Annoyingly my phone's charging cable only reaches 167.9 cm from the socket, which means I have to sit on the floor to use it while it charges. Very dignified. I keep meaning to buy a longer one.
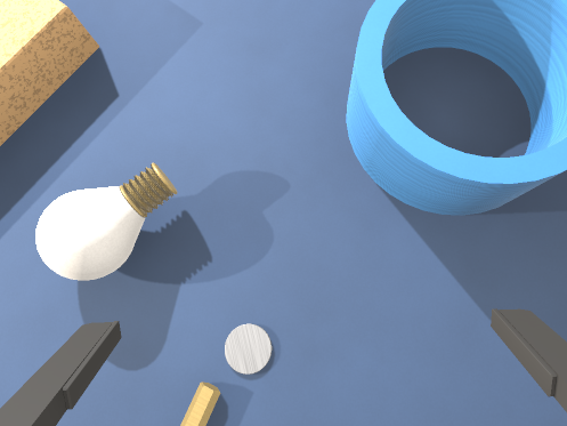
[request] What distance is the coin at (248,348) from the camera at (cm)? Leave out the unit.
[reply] 17.6
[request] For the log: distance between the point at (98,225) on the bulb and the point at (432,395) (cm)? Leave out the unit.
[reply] 14.5
